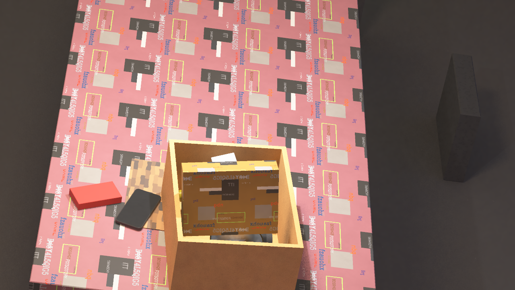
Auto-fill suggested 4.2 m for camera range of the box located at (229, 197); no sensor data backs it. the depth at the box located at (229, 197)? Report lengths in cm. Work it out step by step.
Physical size: about 23.3 cm
Opposite edges: (181, 199), (278, 197)
Size in pixels = sqrt((278 - 181)^2 + (199 - 197)^2) = 97 px
Focal length: about 1800 px
Depth = focal length * physical size / size in pixels = 1800 * 23.3 / 97 = 432.4 cm
